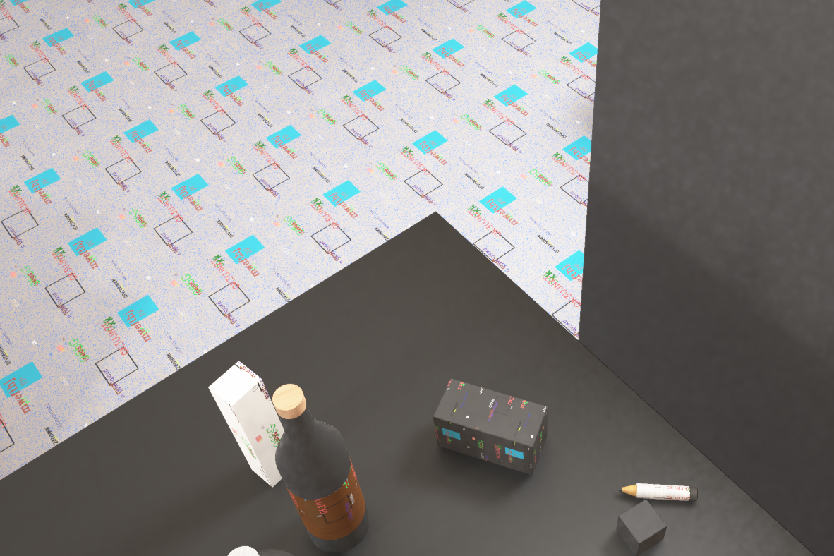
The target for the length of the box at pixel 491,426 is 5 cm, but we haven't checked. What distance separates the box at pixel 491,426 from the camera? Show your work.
Actual size ≈ 14.0 cm
Opposite edges: (437, 408), (544, 442)
Apparent size = √((544 - 437)² + (442 - 408)²) = 112 px
Focal length ≈ 910 px
Depth = focal length × actual size / apparent size = 910 × 14.0 / 112 = 113.8 cm
